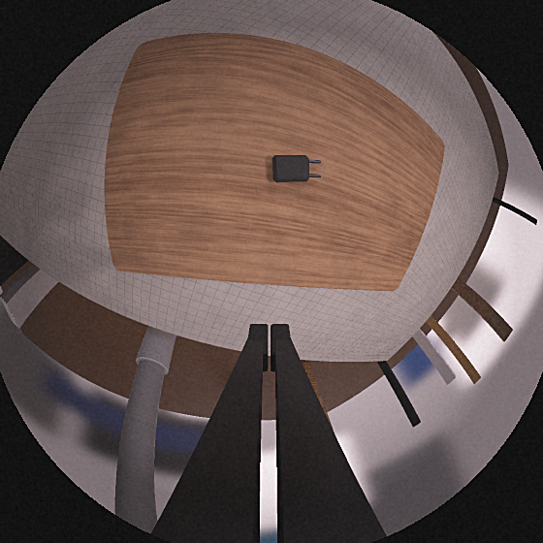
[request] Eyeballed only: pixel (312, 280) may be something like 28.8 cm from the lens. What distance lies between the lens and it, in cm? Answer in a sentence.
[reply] I'd say 29.6 cm.
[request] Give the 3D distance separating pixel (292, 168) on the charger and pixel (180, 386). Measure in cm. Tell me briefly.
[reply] 282.5 cm
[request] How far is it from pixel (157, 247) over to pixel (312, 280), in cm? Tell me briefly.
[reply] Somewhere around 24.8 cm.
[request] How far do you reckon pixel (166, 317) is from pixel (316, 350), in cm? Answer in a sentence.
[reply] My estimate is 35.7 cm.
